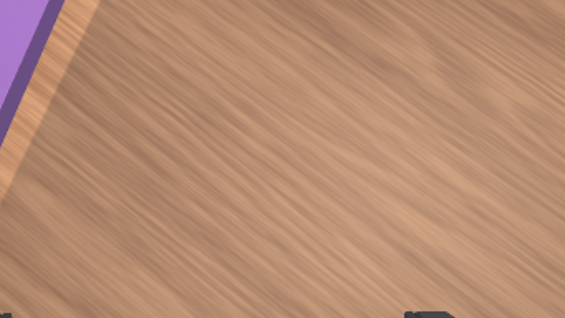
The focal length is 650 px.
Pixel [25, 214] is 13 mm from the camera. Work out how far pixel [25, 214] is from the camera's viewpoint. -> That 13 mm doesn't fit this picture. I'd estimate 12.9 centimeters.
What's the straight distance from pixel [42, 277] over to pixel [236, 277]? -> Approximately 3.9 centimeters
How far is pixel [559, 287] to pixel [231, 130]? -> Approximately 7.4 centimeters
